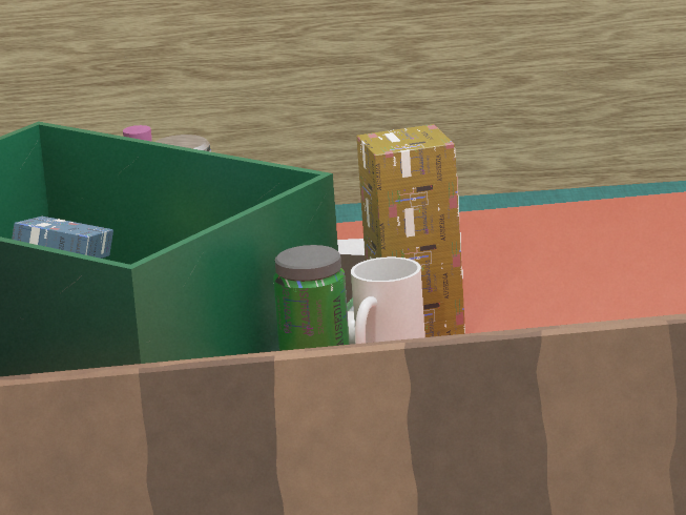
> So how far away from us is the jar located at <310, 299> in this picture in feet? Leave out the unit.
8.3
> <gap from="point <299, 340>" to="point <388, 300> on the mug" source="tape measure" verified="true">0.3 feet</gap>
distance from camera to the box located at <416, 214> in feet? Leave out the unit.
8.5
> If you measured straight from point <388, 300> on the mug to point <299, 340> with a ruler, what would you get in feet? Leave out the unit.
0.3
